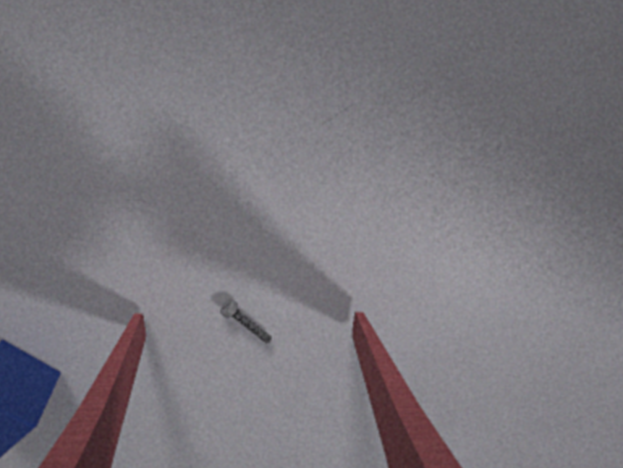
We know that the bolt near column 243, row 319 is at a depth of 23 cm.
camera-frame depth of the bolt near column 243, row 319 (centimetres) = 23
